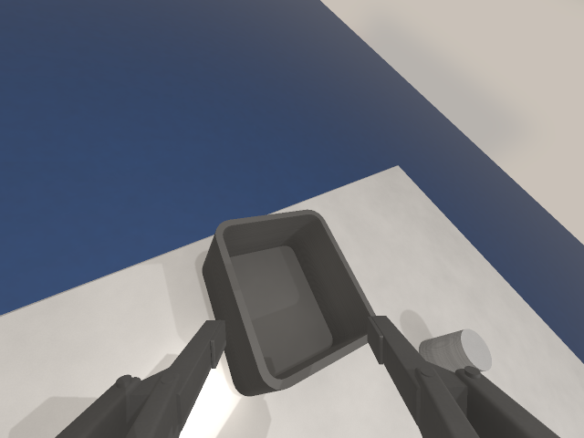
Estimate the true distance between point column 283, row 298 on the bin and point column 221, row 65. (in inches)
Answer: About 96.9 inches, straight-line.
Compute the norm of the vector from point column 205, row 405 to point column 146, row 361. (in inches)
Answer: Around 2.3 inches, point to point.
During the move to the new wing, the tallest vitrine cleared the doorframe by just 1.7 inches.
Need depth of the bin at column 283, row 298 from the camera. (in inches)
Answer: Close to 11.3 inches.
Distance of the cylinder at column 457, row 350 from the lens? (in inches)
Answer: 11 inches, roughly.
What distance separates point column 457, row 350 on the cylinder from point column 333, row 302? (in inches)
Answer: Estimated: 5.6 inches.
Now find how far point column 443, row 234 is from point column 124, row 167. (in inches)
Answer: About 55.9 inches.
